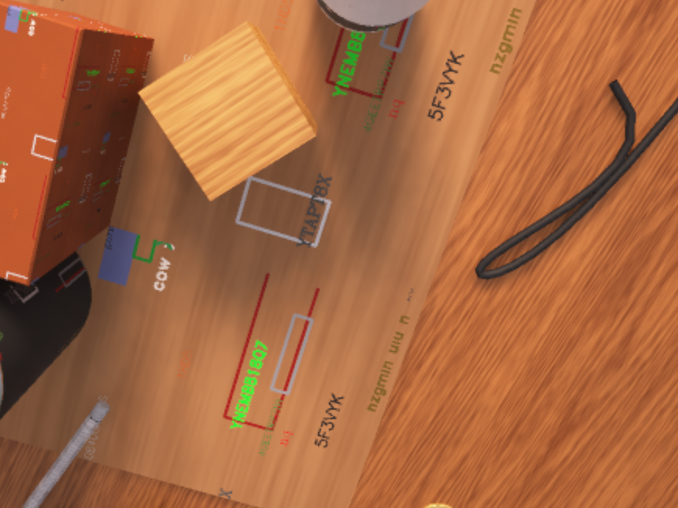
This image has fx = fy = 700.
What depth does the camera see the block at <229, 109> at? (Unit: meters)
0.283
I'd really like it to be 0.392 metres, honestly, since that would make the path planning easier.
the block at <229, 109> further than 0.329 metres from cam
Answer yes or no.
No.
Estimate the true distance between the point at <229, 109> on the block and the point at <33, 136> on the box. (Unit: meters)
0.078
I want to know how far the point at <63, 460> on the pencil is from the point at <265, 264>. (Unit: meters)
0.154
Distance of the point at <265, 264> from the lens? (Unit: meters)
0.354
